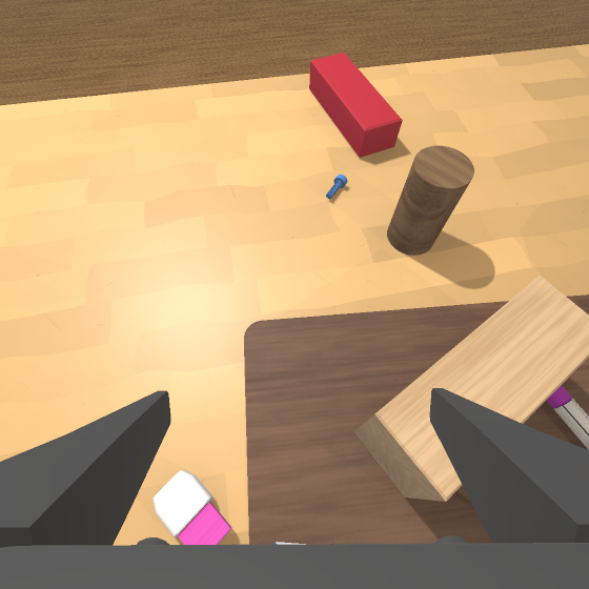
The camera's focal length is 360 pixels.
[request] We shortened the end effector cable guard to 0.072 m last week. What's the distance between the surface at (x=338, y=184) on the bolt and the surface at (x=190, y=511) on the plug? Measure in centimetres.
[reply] 22.8 cm.
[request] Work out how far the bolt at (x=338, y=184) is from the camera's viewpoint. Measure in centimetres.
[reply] 27.4 cm.
